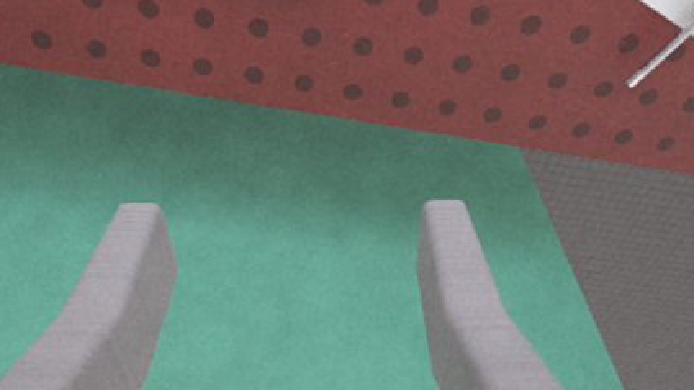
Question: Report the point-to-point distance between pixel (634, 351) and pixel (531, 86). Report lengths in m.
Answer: 1.508 m.

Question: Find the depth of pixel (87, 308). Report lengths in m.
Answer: 0.094 m.

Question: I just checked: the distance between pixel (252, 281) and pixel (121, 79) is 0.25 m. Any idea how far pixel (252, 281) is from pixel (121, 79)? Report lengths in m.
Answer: 0.25 m.

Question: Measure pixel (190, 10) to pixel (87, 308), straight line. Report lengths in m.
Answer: 0.269 m.

